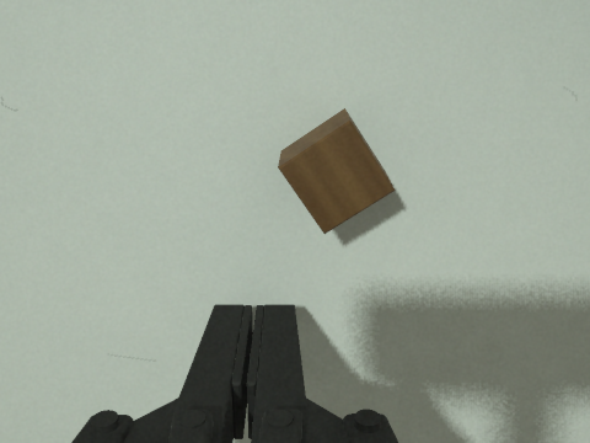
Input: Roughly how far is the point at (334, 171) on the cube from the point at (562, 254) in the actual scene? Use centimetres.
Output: 6.8 cm
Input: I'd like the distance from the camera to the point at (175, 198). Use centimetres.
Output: 15 cm
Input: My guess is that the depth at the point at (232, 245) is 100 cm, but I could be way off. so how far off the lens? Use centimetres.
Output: 15.4 cm
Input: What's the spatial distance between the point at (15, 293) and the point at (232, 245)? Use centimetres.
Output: 6.1 cm
